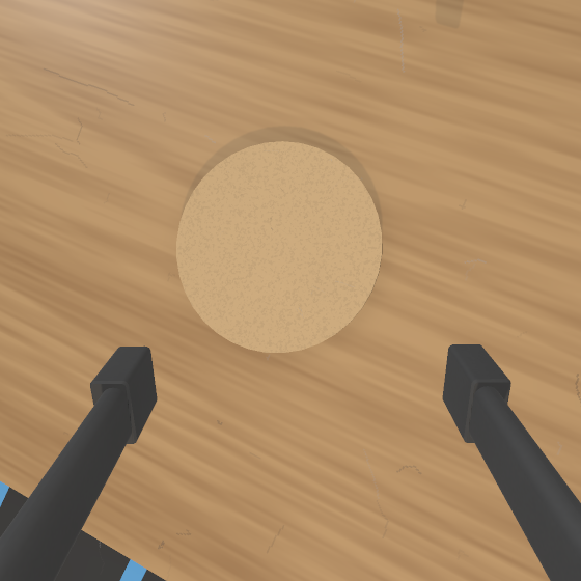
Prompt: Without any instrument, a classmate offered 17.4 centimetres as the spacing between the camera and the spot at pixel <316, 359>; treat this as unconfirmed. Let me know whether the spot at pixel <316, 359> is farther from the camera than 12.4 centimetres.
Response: Yes

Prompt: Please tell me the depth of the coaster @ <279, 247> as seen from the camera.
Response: 19.8 centimetres

